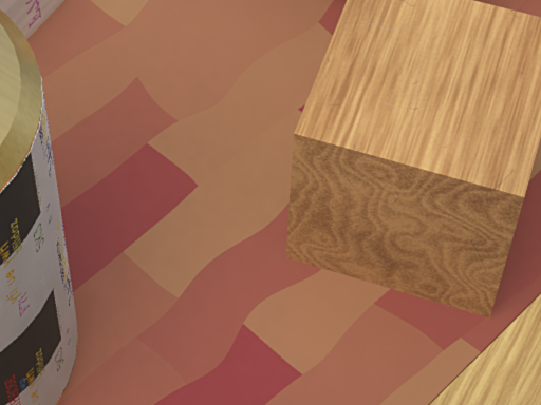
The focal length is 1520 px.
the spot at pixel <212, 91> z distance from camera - 44.8 centimetres.
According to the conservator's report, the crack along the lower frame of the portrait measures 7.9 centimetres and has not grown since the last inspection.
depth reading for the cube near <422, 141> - 36.9 centimetres.
